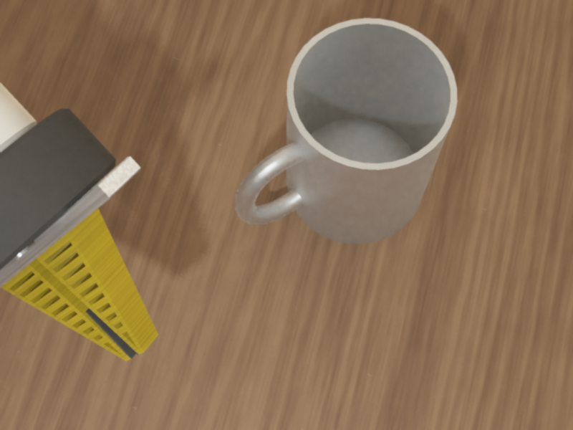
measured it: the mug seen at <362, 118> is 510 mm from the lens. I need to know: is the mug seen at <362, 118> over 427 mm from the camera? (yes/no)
yes
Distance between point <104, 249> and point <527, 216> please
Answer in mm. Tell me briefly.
266 mm
